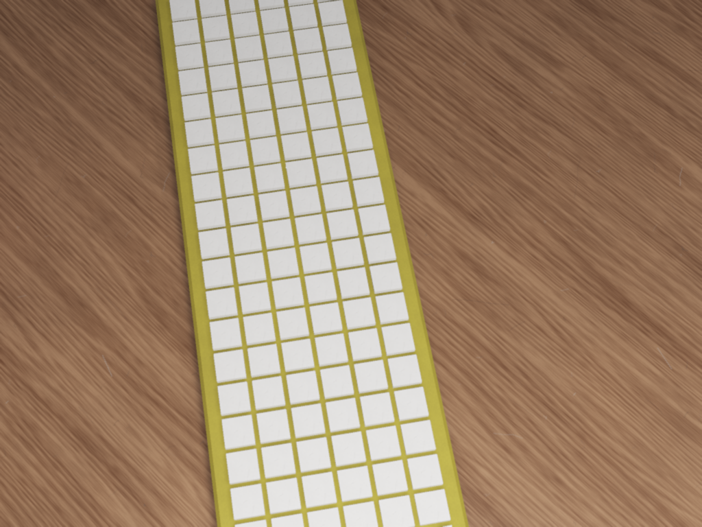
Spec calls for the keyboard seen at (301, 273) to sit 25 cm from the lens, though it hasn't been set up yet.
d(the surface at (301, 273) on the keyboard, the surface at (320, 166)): 7 cm.
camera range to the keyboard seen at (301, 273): 60.4 cm.
